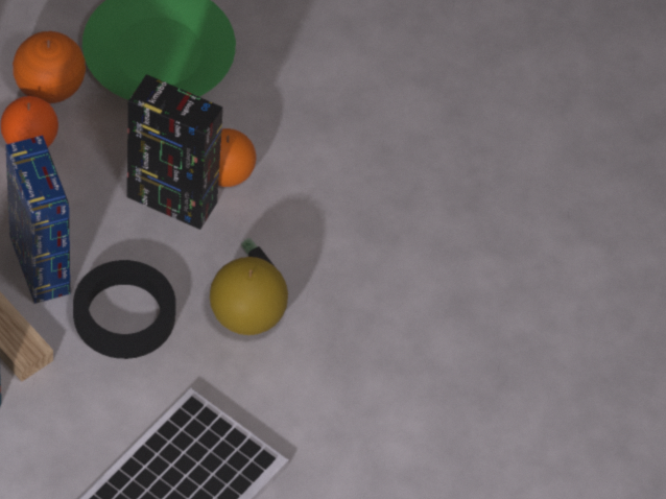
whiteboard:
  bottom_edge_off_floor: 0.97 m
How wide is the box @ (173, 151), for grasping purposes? 0.1 m
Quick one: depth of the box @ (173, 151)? 3.01 m
